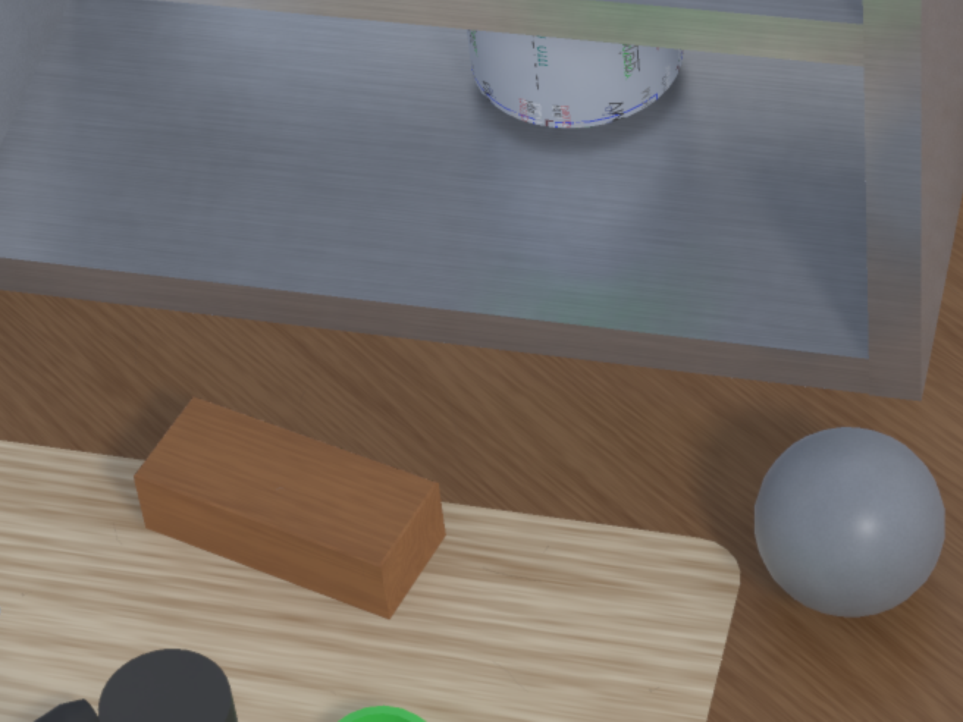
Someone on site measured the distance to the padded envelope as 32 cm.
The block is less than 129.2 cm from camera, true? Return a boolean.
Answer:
True
